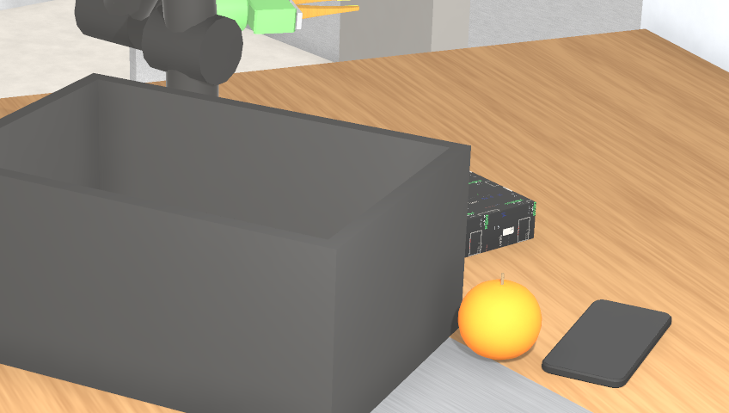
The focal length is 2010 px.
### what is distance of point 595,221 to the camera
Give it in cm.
202 centimeters

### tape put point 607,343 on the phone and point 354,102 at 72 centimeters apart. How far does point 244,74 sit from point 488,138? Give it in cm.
37 centimeters

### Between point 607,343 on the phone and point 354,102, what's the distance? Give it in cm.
72 centimeters

